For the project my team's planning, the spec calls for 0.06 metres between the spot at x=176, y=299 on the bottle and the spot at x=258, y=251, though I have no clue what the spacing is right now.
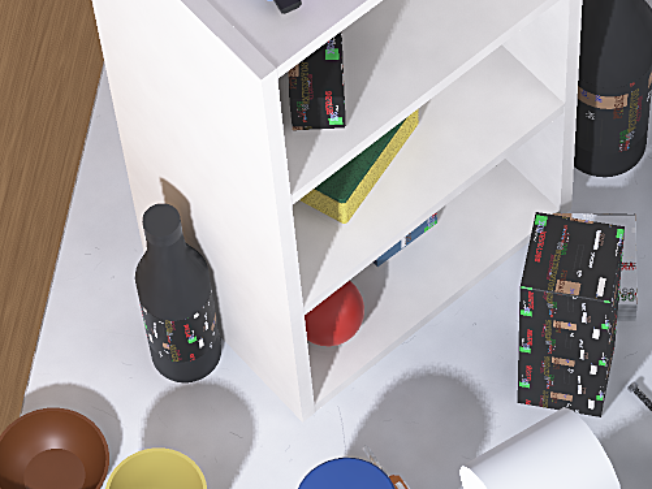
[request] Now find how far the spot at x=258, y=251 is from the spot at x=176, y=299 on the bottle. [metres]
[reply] 0.14 metres
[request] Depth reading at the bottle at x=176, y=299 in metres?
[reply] 2.48 metres
